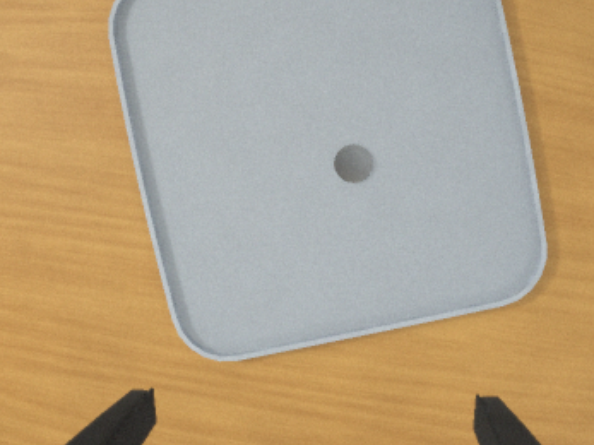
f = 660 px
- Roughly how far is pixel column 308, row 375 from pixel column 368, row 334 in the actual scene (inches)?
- about 1.9 inches
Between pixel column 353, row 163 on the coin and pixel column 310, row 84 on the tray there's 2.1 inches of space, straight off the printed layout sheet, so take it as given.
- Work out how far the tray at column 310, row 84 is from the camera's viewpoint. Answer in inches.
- about 15.1 inches
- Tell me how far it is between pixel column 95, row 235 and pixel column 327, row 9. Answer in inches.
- about 7.8 inches
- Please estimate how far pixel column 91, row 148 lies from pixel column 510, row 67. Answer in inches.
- about 10.2 inches
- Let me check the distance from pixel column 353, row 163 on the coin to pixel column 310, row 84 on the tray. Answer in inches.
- 2.1 inches
